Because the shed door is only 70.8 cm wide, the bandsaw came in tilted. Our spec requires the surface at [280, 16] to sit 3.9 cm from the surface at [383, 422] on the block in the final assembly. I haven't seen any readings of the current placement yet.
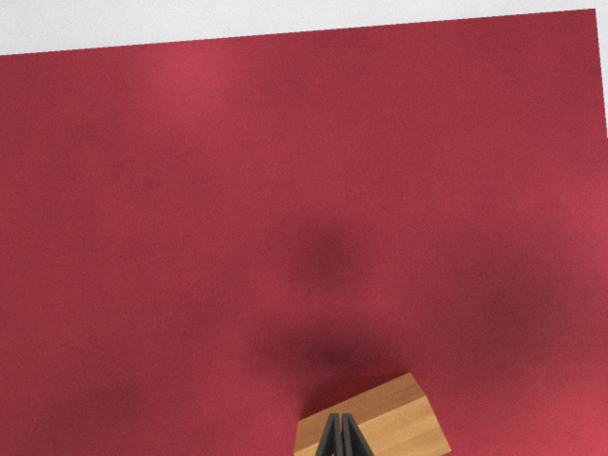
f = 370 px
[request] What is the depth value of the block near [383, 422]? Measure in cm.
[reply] ~14.5 cm
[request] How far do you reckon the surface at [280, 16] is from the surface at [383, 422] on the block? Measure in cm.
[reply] ~19.2 cm
